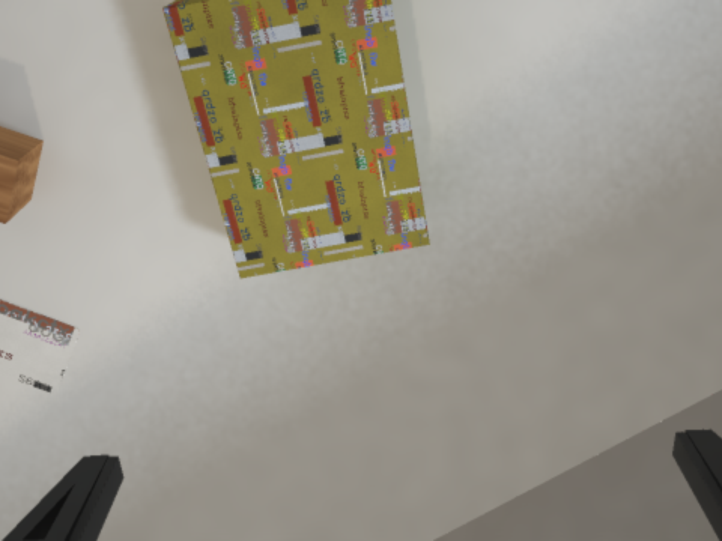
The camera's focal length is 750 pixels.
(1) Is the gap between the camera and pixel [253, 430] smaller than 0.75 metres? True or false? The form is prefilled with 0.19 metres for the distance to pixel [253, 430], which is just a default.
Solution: true
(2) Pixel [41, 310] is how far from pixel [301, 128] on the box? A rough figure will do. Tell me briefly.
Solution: Around 0.21 metres.
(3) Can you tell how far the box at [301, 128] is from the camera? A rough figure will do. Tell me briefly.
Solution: 0.37 metres or so.
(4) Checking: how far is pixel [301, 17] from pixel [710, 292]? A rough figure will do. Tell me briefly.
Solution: I get 0.31 metres.
